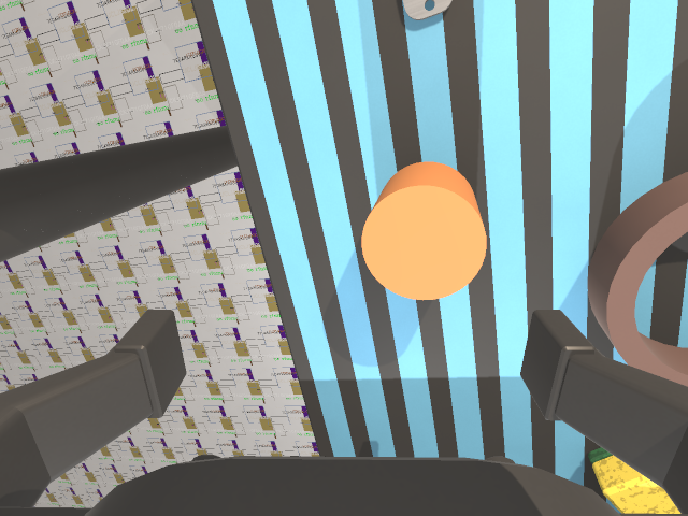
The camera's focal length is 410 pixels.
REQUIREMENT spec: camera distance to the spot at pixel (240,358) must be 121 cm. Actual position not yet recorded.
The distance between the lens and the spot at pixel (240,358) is 128 cm.
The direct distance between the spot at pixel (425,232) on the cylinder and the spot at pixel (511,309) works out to 8 cm.
